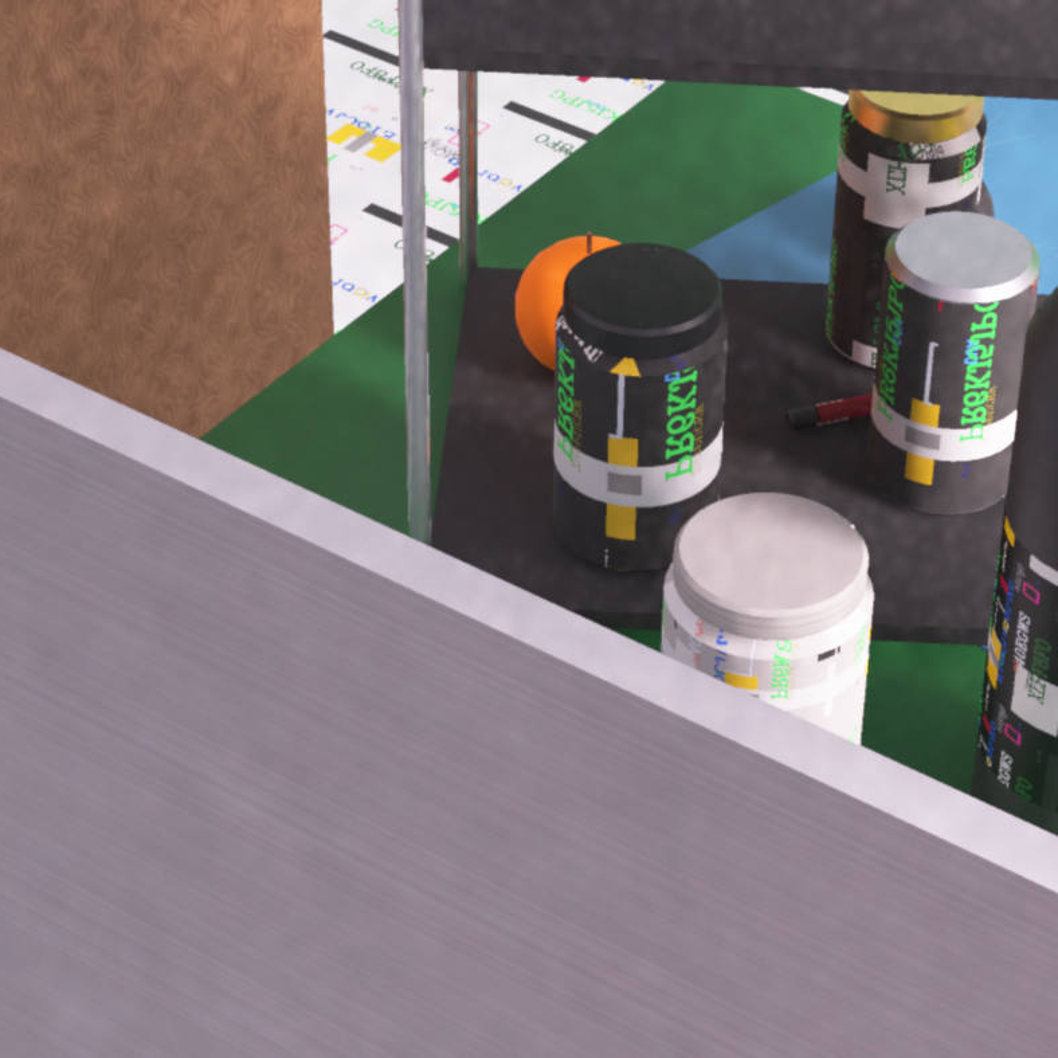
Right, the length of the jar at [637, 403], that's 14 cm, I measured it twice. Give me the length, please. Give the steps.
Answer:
True size ≈ 14.0 cm (your figure)
So the length is 14.0 cm.
